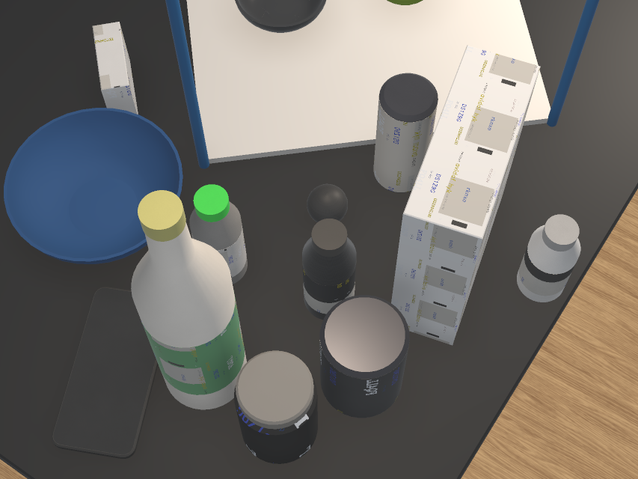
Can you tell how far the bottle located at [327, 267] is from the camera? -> 35.7 in, roughly.
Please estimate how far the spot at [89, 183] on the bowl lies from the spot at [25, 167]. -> It's about 2.5 in.
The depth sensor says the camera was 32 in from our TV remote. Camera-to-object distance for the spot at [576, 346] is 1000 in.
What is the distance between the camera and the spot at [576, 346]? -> 1000 in can't be right. It looks like about 75.1 in.
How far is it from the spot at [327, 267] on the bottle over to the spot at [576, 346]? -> It's about 43.8 in.
